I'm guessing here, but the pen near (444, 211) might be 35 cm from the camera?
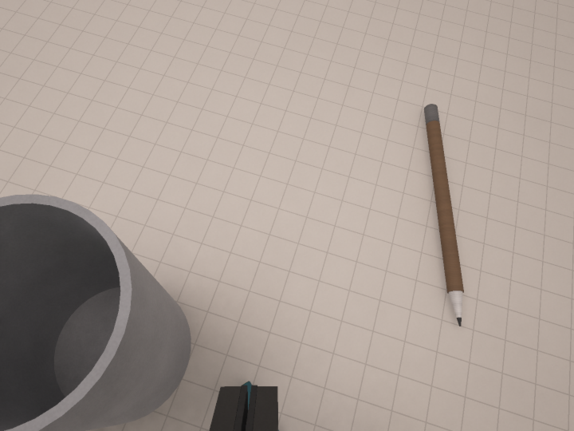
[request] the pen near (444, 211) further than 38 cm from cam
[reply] nope
